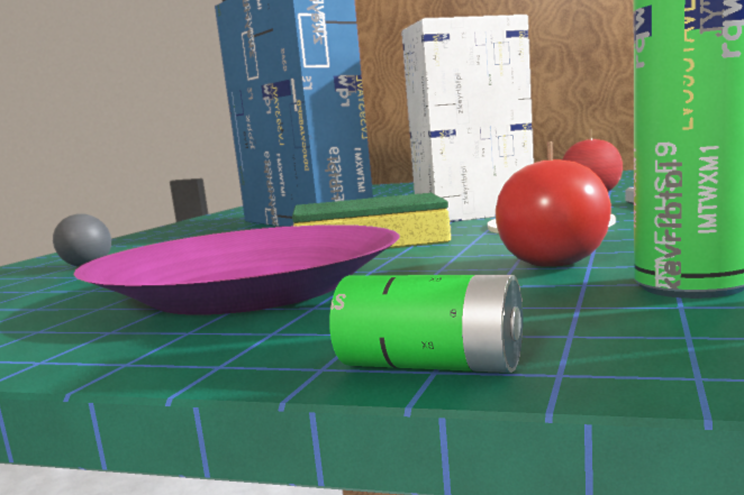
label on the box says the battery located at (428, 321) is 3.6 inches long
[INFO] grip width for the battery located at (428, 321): 1.7 inches
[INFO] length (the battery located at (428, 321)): 3.6 inches
